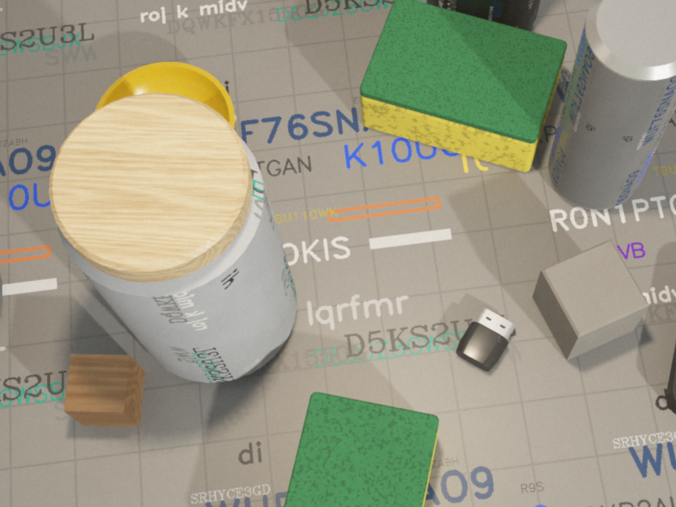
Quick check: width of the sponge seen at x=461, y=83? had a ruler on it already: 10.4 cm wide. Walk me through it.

Real size ≈ 10.4 cm (given)
No estimate is needed, so the answer is 10.4 cm.
